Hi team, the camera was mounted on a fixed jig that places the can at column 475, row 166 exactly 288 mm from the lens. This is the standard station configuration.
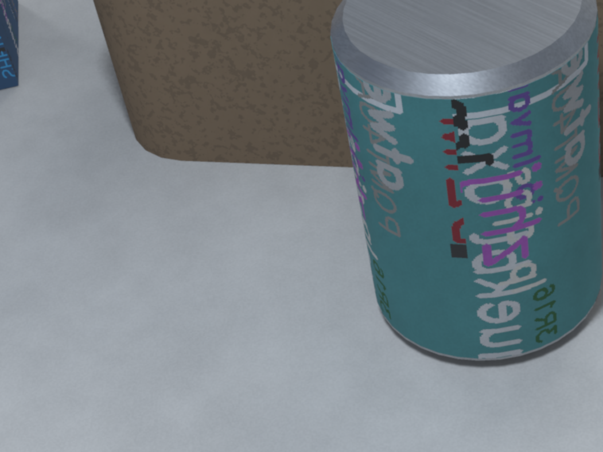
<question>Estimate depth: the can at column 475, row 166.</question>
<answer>The stated value is 288 mm.</answer>
